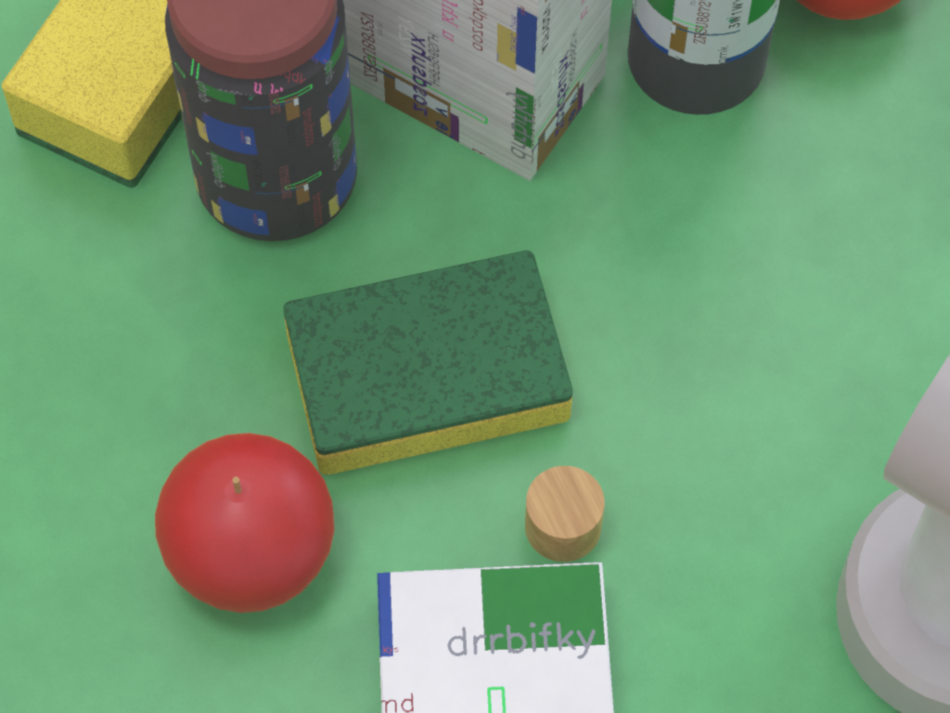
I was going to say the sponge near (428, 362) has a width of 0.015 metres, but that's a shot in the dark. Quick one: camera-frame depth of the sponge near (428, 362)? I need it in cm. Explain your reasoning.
Physical size ~ 7.1 cm
Opposite edges: (410, 275), (448, 448)
Size in the image = sqrt((448 - 410)**2 + (448 - 275)**2) = 177 px
Focal length ~ 2520 px
Distance from the camera = focal length * physical size / size in the image = 2520 * 7.1 / 177 = 101.1 cm
